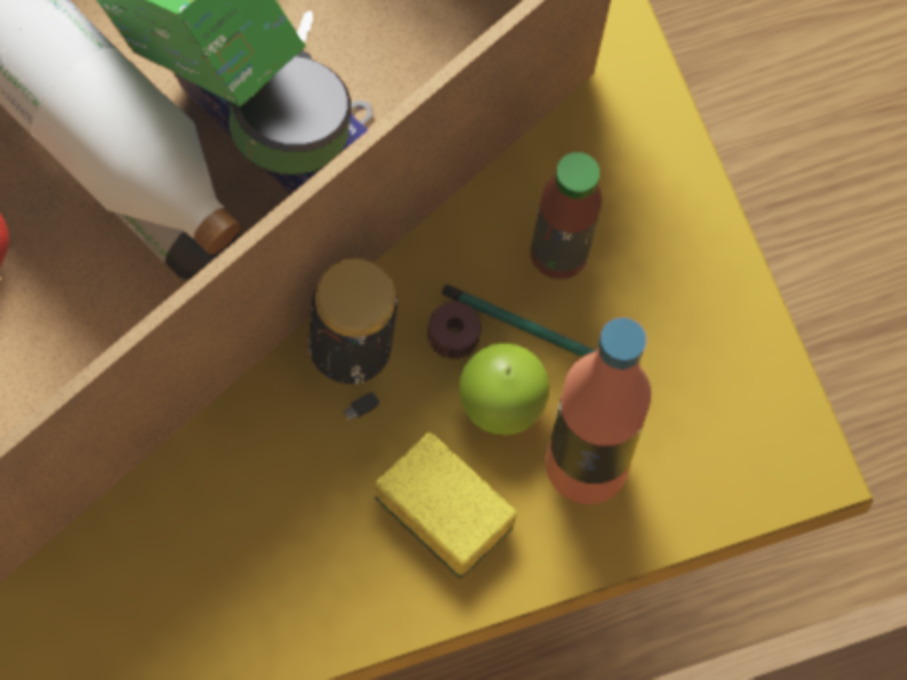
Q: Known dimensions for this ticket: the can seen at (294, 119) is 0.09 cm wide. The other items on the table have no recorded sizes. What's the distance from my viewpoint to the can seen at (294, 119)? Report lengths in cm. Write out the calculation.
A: 0.09 cm can't be right, so I'll go by the picture.
Physical size ≈ 8.7 cm
Endpoints: (247, 157), (346, 86)
Size in pixels = √((346 - 247)² + (157 - 86)²) = 122 px
Focal length ≈ 3470 px
Distance = focal length × physical size / size in pixels = 3470 × 8.7 / 122 = 247.5 cm
